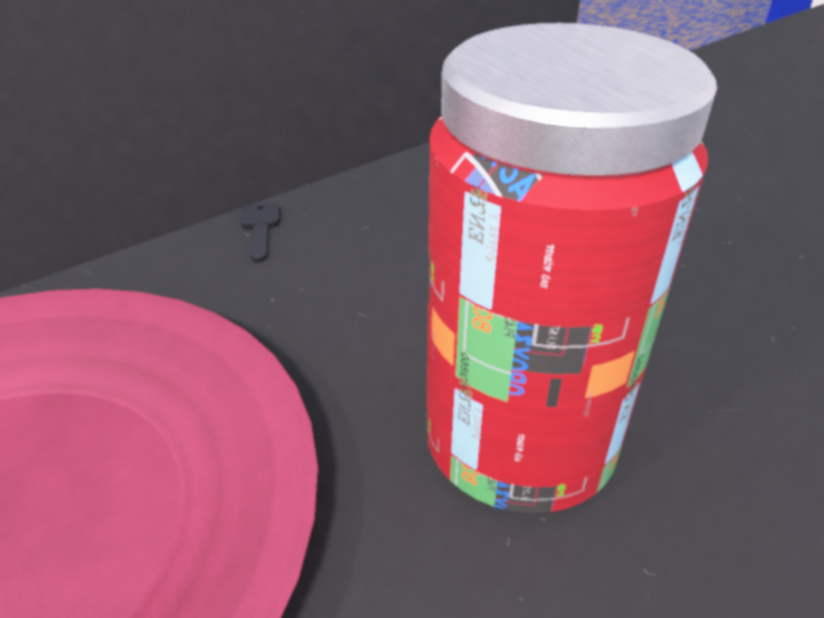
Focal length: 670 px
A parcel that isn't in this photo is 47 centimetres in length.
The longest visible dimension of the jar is 15 centimetres.
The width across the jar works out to 6 centimetres.
